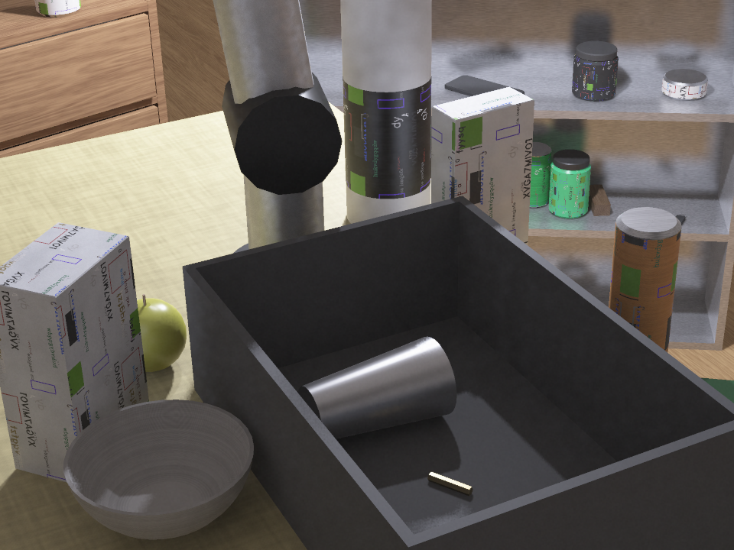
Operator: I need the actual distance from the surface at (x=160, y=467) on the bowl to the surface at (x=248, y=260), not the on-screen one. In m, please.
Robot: 0.182
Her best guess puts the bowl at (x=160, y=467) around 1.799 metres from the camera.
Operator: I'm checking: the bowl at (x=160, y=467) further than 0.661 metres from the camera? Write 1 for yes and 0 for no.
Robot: 1
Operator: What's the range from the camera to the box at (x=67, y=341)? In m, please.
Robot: 0.964
